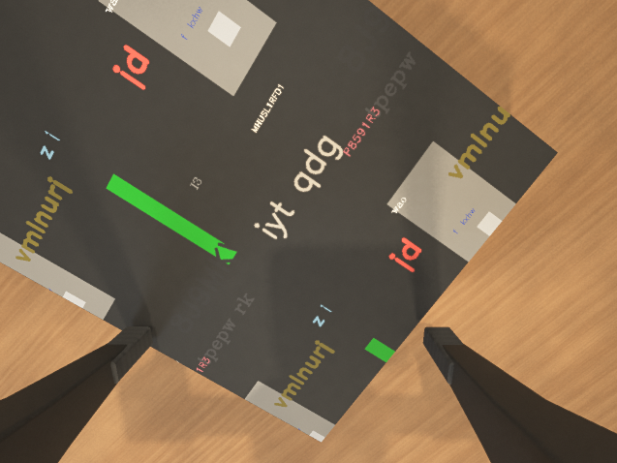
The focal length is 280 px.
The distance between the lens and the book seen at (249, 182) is 100 mm.
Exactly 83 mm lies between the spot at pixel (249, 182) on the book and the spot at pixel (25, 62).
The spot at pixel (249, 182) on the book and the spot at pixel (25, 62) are 83 mm apart.
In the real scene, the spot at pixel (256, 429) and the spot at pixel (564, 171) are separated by 191 mm, point to point.
